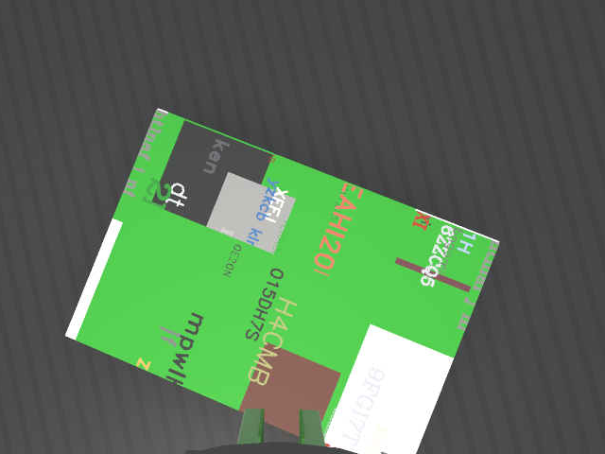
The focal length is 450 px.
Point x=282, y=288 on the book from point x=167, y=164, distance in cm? 9.4cm
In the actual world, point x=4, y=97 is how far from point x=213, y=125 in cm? 13.9cm
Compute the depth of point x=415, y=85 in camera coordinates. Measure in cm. 28.6cm
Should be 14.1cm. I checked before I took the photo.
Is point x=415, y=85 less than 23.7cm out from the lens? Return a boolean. True
